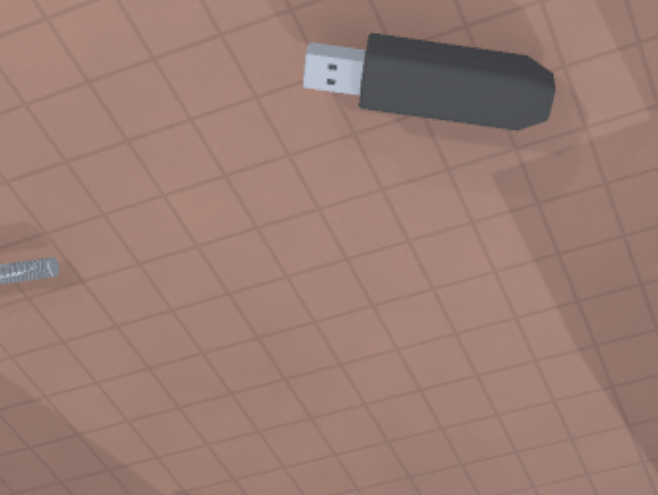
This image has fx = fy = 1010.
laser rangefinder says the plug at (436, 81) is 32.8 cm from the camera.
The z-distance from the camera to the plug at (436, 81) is 32.8 cm.
